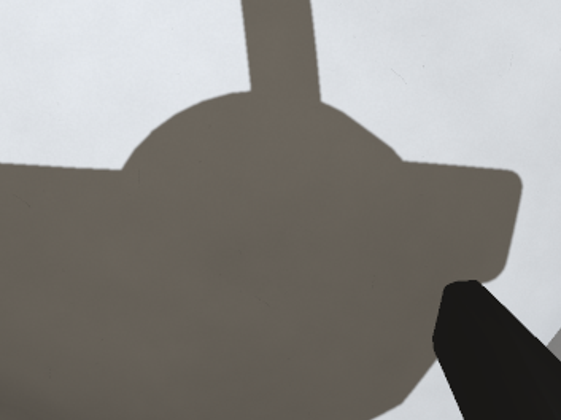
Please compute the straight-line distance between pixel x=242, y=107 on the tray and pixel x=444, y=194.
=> 6.9 centimetres.
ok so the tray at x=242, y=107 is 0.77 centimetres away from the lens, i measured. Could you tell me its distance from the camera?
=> It looks closer to 16.2 centimetres, so I'd double-check that 0.77 centimetres.
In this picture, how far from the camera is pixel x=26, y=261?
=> 17.3 centimetres.
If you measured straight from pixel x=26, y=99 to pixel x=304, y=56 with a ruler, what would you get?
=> 7.8 centimetres.
